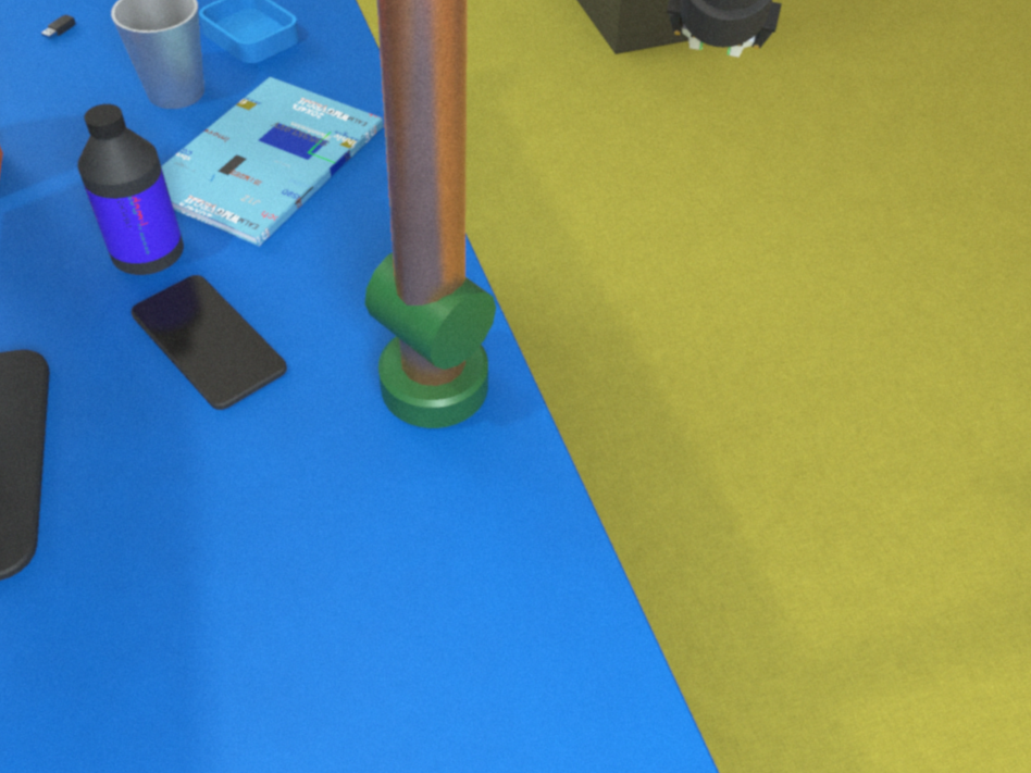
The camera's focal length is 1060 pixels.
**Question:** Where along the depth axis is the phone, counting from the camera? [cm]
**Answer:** 89.9

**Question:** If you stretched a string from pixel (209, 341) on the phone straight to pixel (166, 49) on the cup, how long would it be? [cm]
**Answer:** 34.7

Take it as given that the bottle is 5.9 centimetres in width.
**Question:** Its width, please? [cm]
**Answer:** 5.9

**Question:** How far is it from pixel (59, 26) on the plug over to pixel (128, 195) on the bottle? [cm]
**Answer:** 40.8

